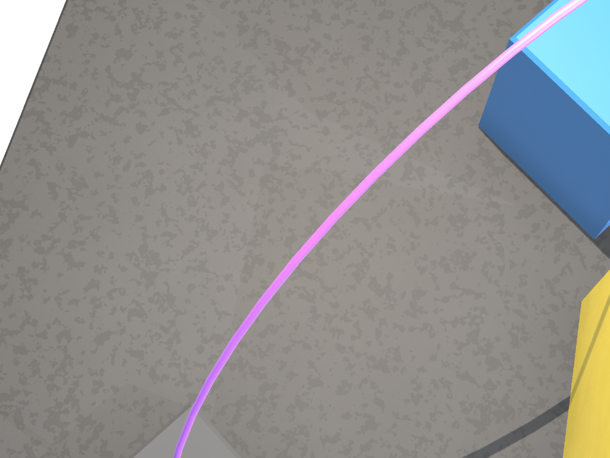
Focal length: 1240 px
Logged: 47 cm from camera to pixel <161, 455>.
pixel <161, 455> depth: 47 cm
